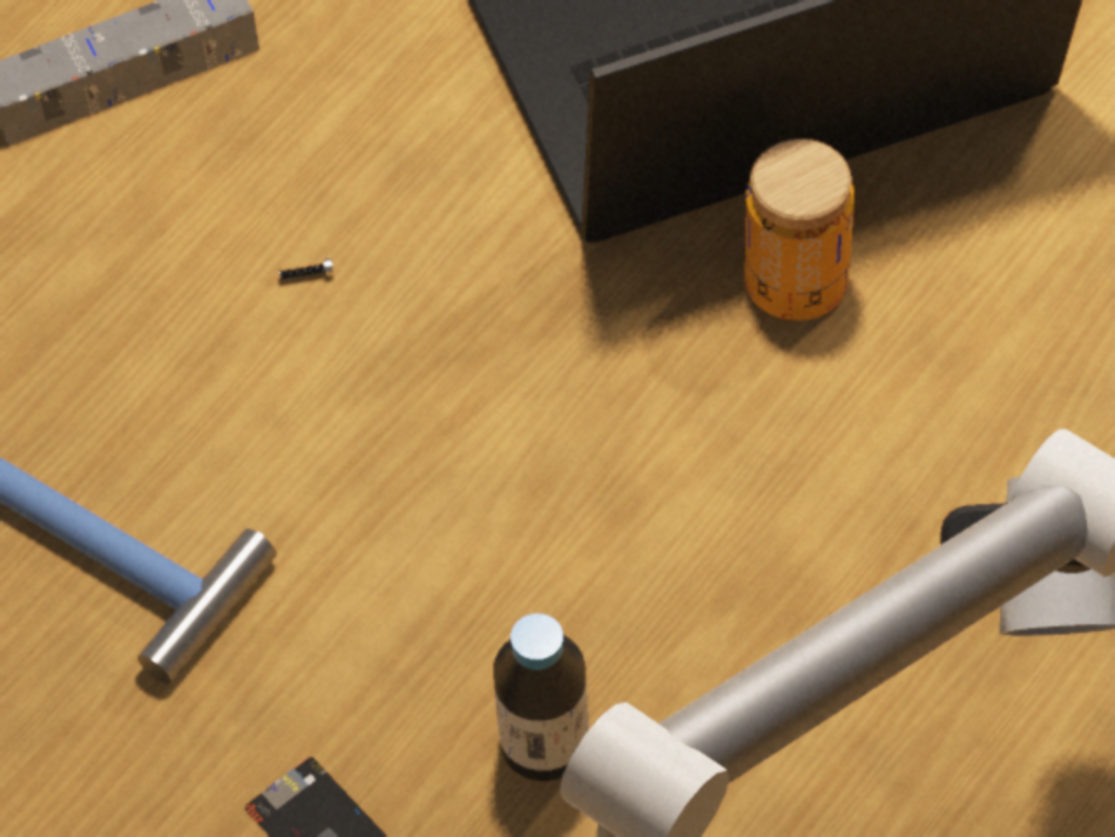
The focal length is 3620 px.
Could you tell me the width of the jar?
7cm
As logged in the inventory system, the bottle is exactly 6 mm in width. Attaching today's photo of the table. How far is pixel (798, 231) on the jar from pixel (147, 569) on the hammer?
47cm
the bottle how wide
About 6cm, going by the photo. Is 6 mm a typo?
